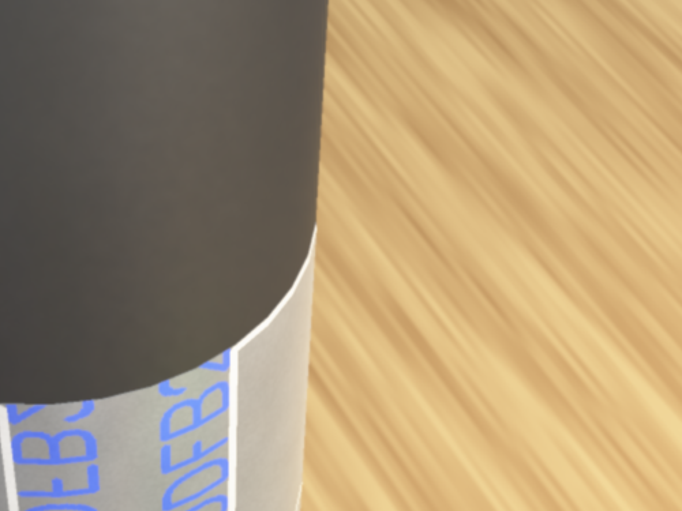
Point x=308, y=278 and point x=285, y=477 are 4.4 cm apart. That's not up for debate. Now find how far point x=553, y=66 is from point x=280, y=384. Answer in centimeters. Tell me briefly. A straight line from point x=280, y=384 to point x=553, y=66 would be 29.4 centimetres long.
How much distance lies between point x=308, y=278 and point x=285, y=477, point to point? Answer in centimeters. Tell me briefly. Straight-line distance, point x=308, y=278 to point x=285, y=477: 4.4 centimetres.
